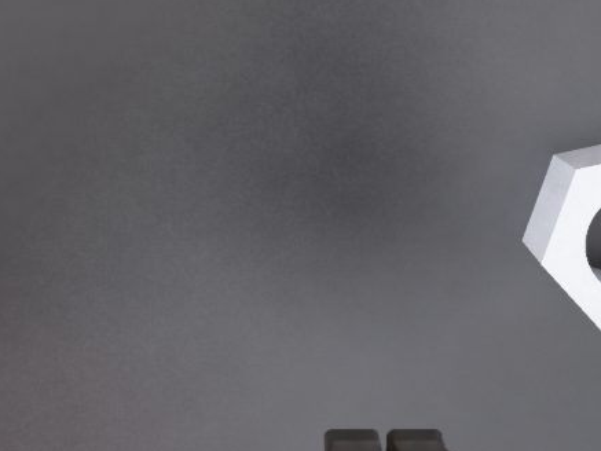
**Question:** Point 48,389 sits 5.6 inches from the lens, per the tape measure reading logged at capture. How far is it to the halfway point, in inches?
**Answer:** 2.8 inches

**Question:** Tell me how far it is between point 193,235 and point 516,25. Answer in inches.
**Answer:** 2.3 inches

